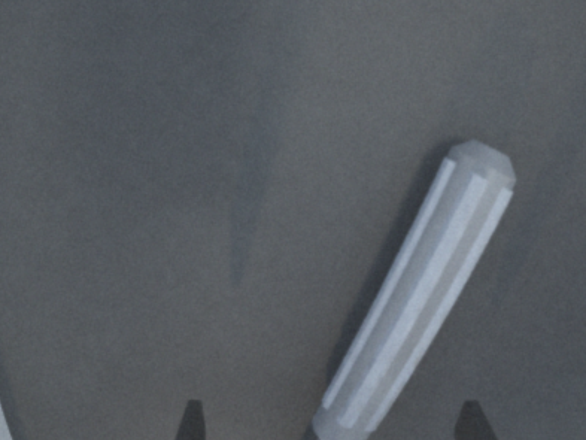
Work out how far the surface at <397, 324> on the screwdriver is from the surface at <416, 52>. About 4.8 cm.
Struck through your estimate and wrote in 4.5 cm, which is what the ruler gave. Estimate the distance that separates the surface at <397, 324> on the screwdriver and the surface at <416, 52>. 4.5 cm.
